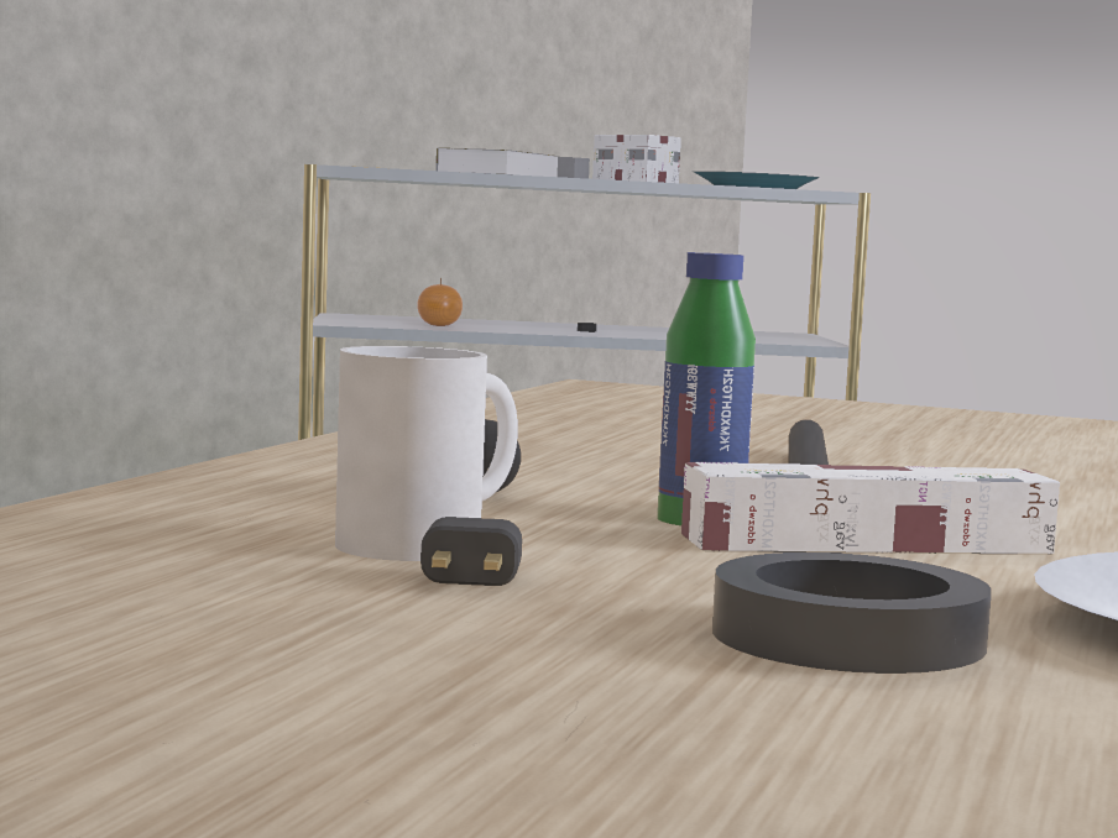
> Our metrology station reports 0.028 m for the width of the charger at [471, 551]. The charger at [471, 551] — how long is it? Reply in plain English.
0.043 m end to end.
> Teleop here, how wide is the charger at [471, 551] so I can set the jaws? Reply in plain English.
0.028 m wide.
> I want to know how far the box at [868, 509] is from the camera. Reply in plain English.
The camera is 0.878 m from the box at [868, 509].
